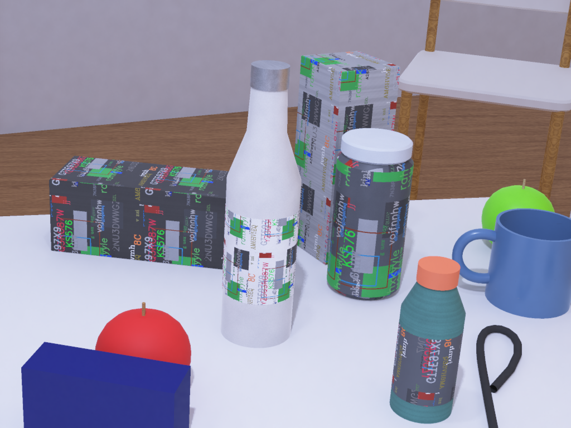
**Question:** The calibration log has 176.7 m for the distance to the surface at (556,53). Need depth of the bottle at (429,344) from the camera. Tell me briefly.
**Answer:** Around 27.6 inches.

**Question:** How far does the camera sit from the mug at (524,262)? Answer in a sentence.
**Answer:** That's 34.5 inches.

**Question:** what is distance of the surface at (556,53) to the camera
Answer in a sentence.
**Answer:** It looks closer to 176.7 inches, so I'd double-check that 176.7 m.

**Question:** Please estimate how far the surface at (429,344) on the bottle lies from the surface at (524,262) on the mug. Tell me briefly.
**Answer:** 8.4 inches or so.

